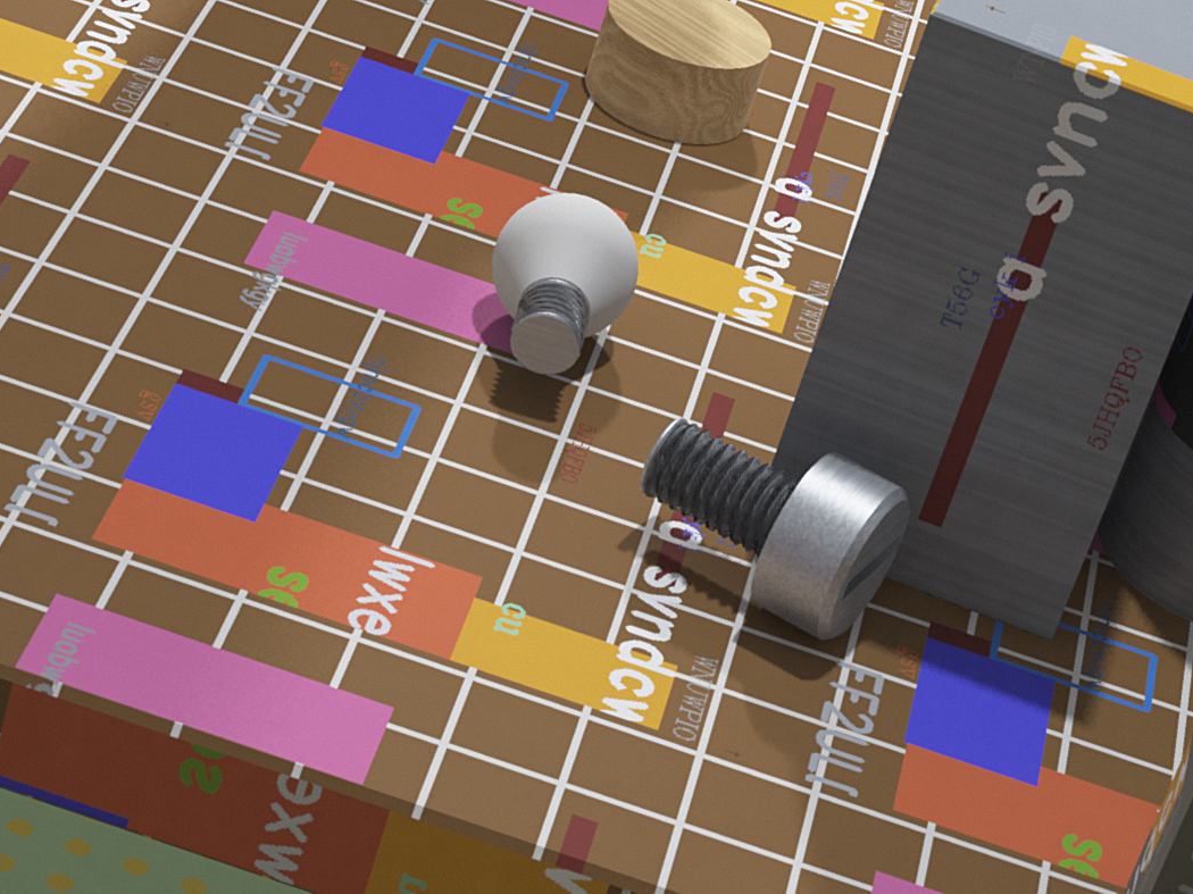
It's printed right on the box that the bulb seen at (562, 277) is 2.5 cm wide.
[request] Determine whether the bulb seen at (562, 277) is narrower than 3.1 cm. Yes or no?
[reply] Yes.
